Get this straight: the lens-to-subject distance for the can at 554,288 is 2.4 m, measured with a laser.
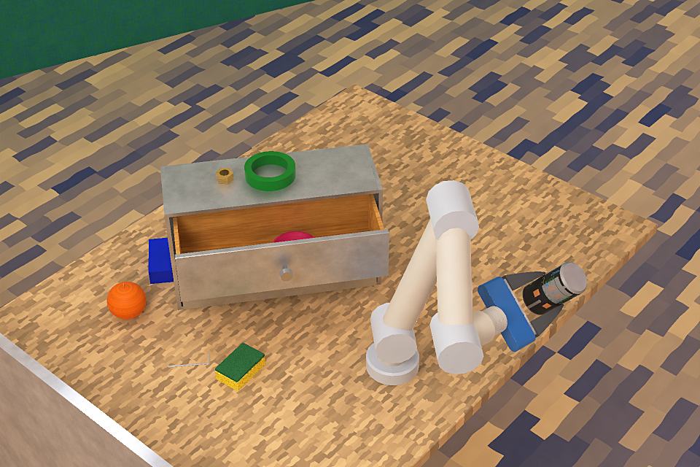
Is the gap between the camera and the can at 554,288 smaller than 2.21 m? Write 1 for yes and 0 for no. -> 0
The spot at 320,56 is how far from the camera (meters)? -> 5.25 m
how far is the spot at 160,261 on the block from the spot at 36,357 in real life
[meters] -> 0.39 m
